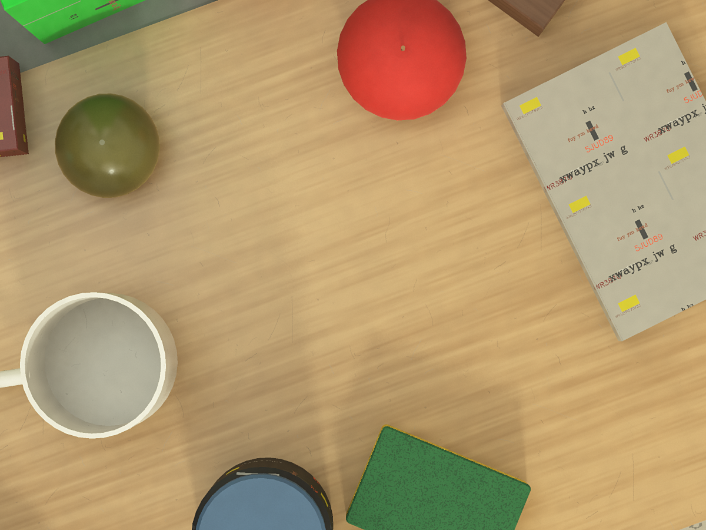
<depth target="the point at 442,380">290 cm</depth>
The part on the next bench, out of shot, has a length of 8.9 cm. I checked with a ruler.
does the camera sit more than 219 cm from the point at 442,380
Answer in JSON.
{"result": true}
